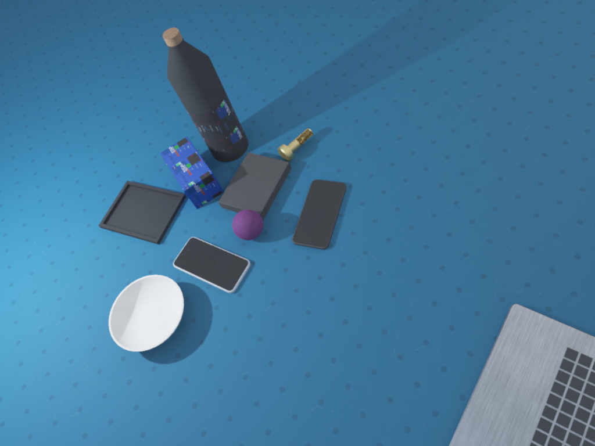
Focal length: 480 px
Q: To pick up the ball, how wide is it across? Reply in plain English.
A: About 5.8 centimeters across.
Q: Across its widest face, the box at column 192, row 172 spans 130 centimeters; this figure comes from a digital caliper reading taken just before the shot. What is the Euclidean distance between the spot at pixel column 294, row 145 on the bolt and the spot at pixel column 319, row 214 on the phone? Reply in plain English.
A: They're about 17.7 centimeters apart.
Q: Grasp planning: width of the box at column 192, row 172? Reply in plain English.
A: It looks closer to 6.9 centimeters, so I'd double-check that 130 centimeters.
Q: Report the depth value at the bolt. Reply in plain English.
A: Approximately 102.2 centimeters.
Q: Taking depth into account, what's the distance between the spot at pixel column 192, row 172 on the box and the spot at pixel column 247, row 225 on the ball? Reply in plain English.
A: They're about 18.2 centimeters apart.
